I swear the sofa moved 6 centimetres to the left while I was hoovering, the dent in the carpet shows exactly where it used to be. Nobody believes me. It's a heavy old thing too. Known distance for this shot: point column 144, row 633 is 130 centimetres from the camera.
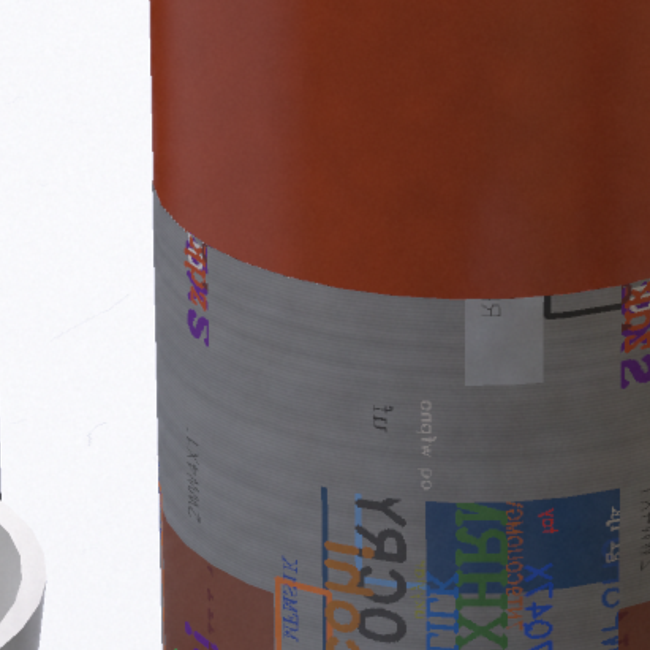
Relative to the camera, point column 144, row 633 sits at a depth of 130 centimetres.
